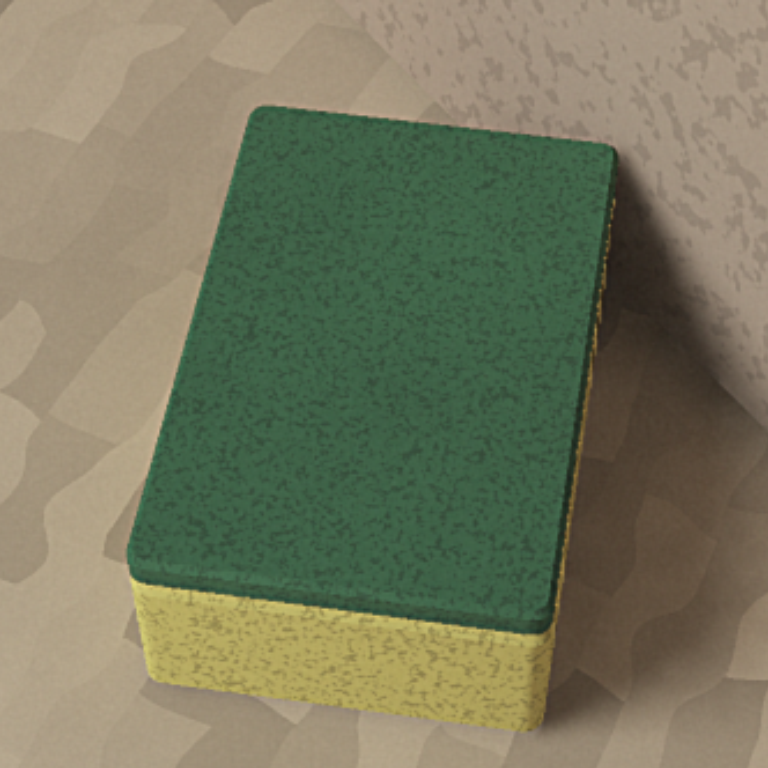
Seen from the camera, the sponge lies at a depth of 33.1 cm.
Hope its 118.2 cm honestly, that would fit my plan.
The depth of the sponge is 33.1 cm.
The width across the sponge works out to 6.3 cm.
